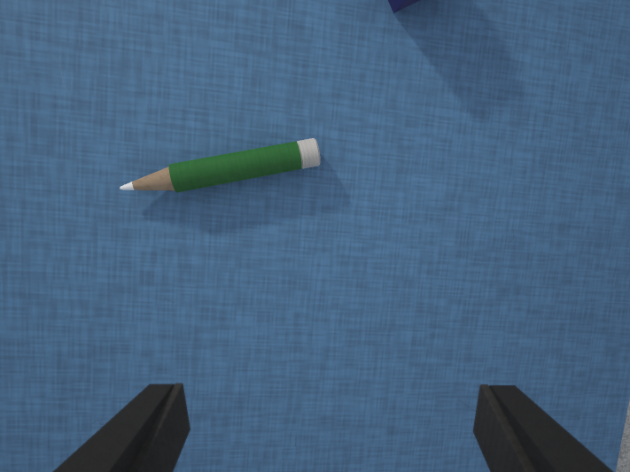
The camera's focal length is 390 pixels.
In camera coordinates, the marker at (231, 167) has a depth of 246 millimeters.
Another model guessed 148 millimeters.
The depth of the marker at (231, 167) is 246 millimeters.
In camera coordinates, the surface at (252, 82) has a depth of 259 millimeters.
